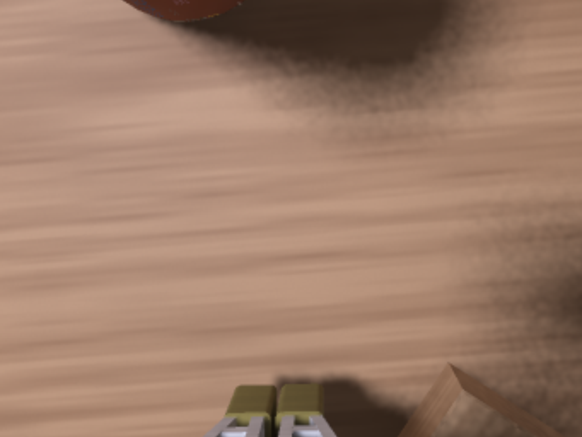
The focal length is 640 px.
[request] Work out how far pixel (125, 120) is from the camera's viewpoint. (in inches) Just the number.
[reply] 7
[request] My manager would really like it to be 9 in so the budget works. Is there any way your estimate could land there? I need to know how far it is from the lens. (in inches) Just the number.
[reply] 7
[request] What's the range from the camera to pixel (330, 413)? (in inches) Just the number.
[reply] 7.1
